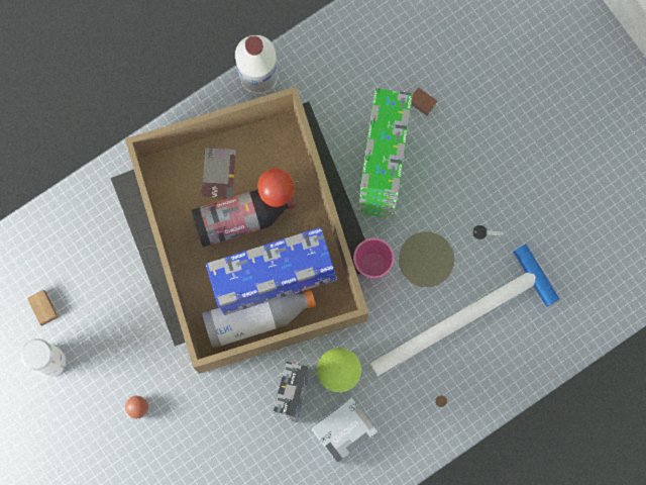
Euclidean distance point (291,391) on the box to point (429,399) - 0.29 m
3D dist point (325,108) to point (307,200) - 0.17 m
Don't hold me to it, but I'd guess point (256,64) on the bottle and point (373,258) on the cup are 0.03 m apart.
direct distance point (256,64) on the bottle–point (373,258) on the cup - 0.39 m
